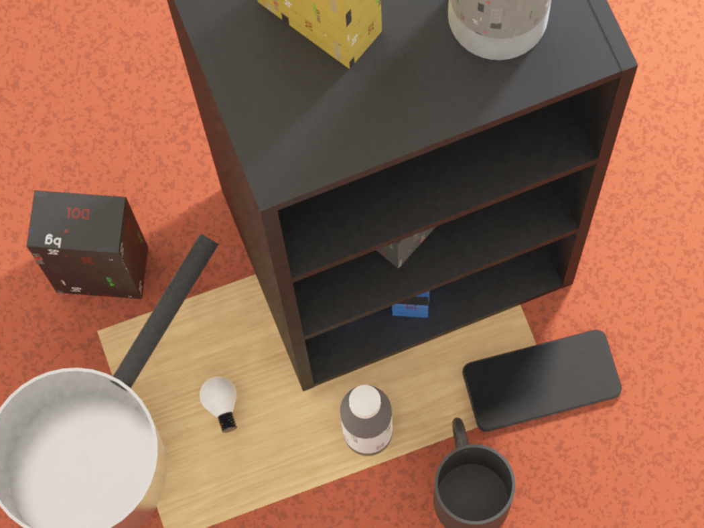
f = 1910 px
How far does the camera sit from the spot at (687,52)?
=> ~7 ft
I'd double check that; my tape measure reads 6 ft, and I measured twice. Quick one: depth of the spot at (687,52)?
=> 6 ft
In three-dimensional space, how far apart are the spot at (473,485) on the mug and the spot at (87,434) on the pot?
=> ~1 ft
